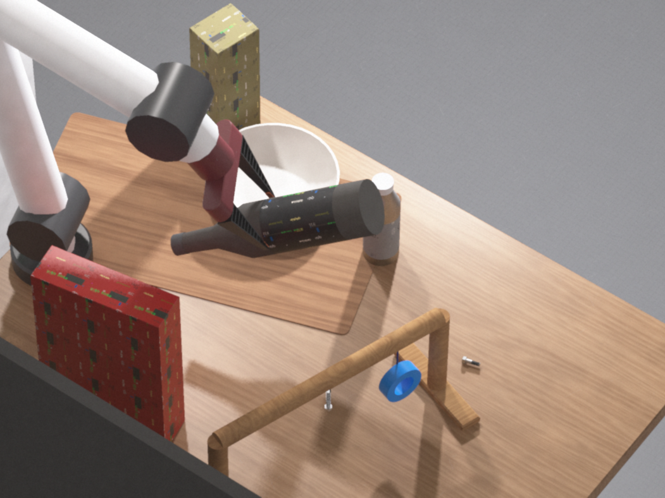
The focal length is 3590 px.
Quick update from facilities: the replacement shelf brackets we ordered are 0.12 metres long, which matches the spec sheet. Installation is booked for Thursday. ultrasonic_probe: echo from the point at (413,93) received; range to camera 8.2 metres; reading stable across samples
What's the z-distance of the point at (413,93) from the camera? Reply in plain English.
The distance from the camera to the point at (413,93) is 8.2 metres.
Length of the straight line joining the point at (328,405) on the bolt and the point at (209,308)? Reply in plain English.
Measured in 3D, the distance from the point at (328,405) on the bolt to the point at (209,308) is 0.4 metres.
